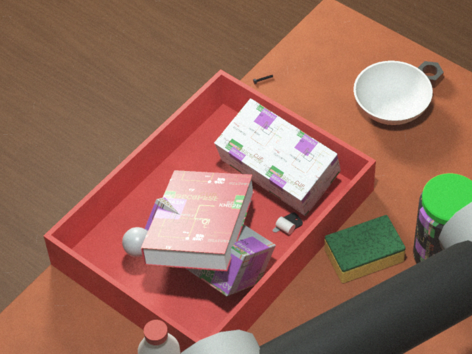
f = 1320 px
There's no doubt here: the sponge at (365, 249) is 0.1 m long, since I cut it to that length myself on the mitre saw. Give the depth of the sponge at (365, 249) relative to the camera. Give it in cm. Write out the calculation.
Physical size = 10.0 cm (from the question)
Endpoints: (330, 260), (398, 236)
Apparent size = sqrt((398 - 330)**2 + (260 - 236)**2) = 72 px
Distance from the camera = focal length * physical size / apparent size = 1320 * 10.0 / 72 = 183.3 cm
